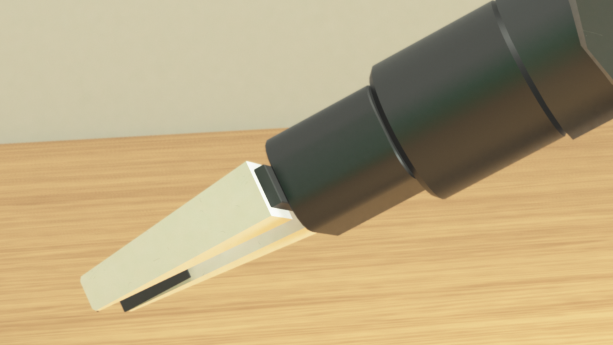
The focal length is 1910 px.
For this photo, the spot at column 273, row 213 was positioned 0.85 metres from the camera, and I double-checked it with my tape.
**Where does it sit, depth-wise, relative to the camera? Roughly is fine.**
0.85 metres

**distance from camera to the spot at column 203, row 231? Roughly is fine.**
0.86 metres

